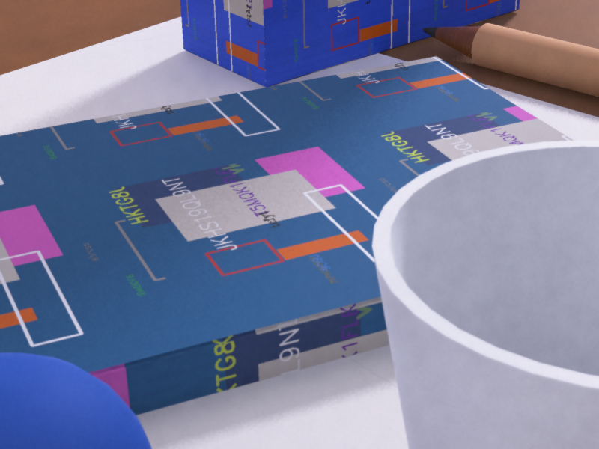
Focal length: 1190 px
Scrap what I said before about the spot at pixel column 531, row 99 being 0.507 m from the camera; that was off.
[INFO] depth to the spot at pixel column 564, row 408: 0.173 m
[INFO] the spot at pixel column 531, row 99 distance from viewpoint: 0.47 m
